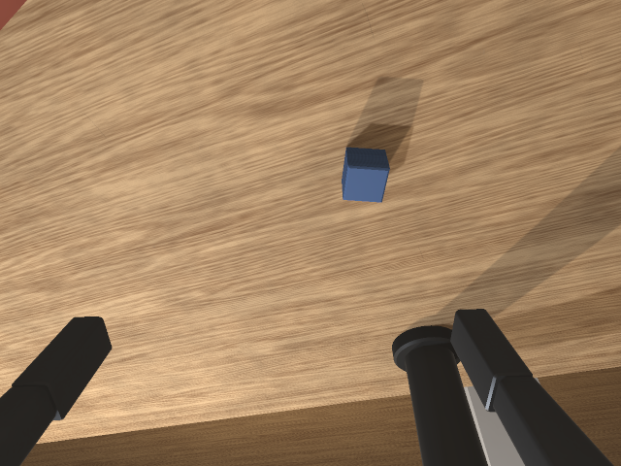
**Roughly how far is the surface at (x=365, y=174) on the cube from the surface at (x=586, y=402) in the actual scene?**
2.77 metres

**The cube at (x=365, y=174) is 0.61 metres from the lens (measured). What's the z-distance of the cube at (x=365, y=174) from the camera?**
0.61 metres

